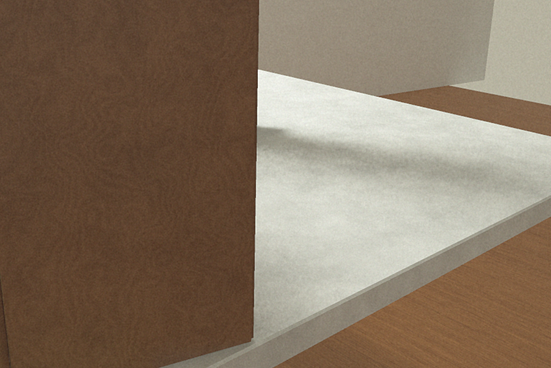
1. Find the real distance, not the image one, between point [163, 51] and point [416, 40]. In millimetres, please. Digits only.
4834
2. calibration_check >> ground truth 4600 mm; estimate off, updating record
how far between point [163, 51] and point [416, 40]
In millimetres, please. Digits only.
4600
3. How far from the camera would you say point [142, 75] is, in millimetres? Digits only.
354
